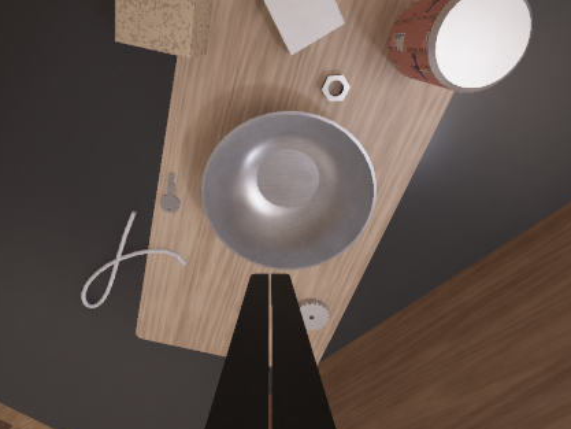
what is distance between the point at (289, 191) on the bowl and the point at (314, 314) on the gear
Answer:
19.7 cm.
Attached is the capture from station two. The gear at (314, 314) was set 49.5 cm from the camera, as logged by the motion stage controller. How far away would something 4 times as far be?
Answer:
198 cm.
